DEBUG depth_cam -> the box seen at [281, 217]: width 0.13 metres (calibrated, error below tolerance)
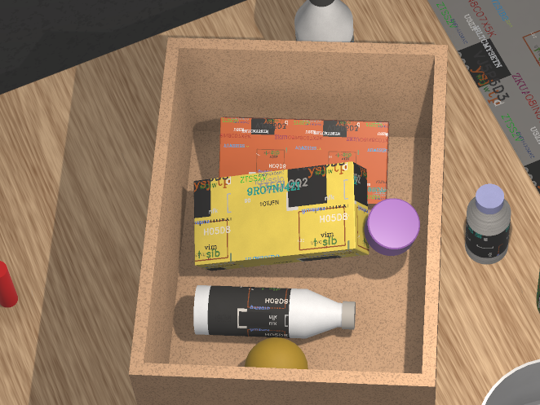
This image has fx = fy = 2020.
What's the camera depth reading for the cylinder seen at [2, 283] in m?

2.89

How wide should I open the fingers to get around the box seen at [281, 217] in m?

0.13

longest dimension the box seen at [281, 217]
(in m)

0.26

